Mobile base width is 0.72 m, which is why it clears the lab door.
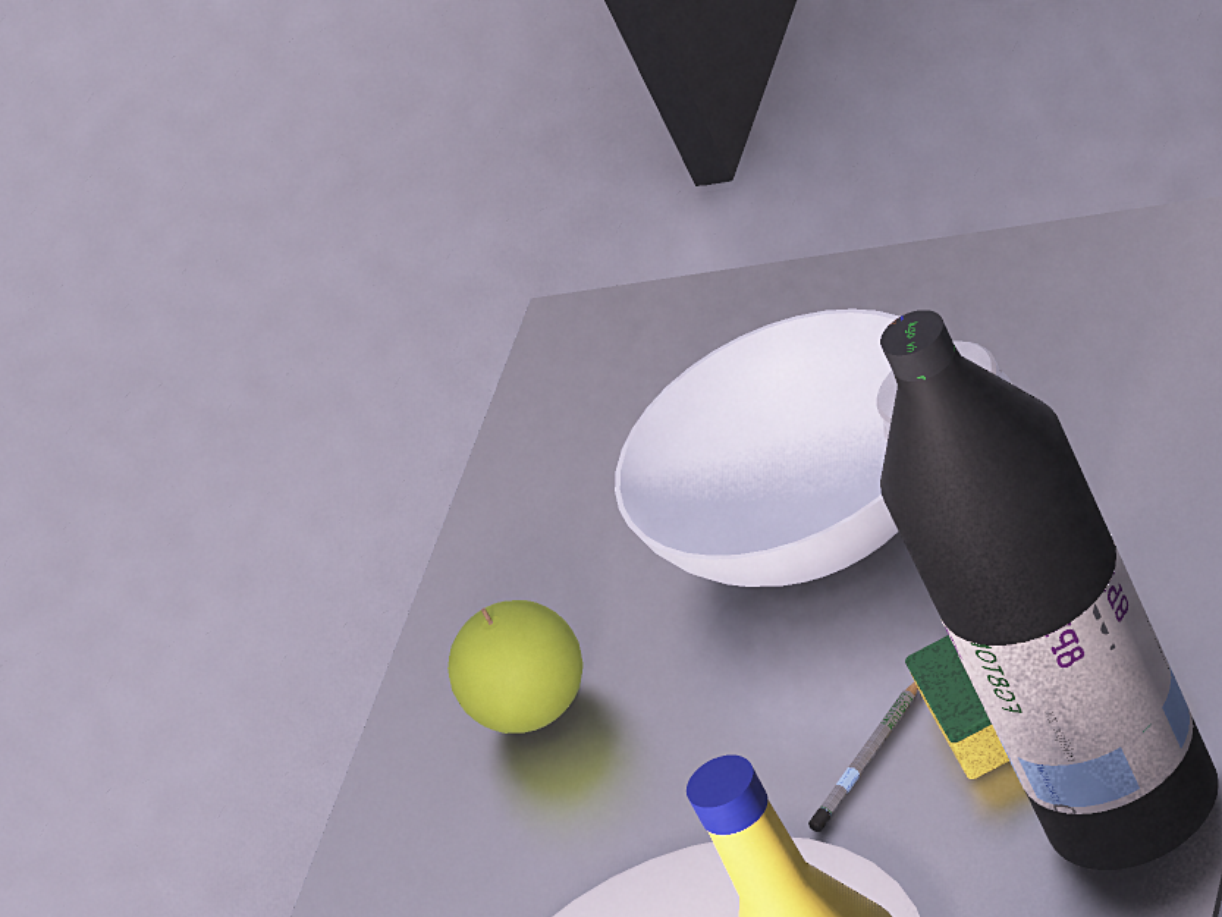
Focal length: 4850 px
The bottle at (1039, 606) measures 0.09 m across.
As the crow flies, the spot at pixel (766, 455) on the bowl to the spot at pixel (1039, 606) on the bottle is 0.45 m.
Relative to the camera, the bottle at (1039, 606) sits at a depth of 2.22 m.
